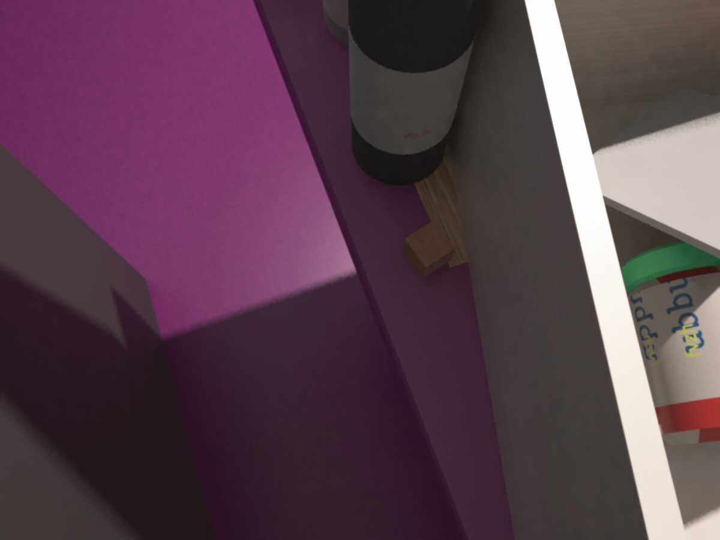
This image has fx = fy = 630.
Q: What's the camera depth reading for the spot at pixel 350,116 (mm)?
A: 411 millimetres
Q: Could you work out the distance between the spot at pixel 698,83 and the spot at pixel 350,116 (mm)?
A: 219 millimetres
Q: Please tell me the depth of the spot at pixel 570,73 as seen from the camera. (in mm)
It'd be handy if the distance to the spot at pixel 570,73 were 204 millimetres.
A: 221 millimetres
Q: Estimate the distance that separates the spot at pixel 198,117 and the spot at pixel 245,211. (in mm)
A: 228 millimetres
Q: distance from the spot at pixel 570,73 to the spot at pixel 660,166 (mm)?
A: 125 millimetres
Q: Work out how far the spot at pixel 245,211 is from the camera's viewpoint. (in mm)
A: 1202 millimetres
